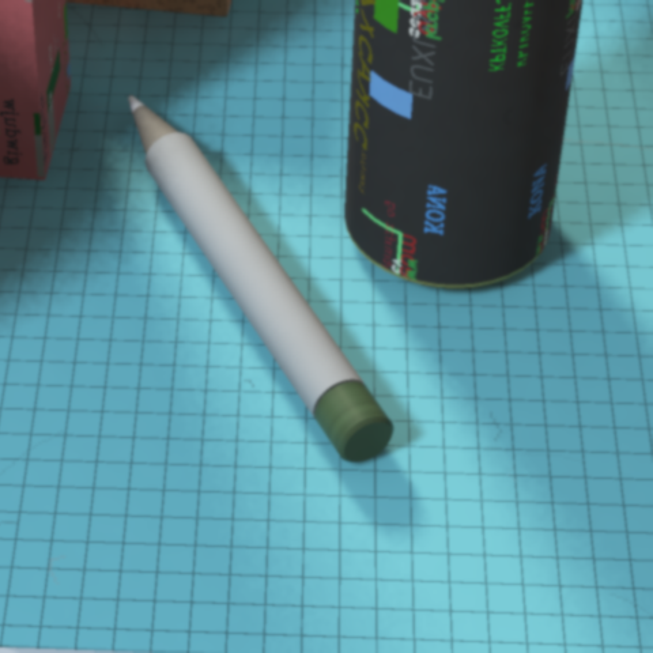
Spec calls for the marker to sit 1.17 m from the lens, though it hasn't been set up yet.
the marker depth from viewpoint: 0.53 m.
